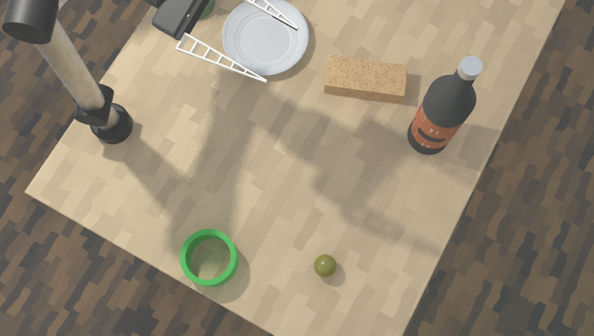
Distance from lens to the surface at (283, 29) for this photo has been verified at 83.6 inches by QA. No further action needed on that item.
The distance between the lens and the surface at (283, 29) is 83.6 inches.
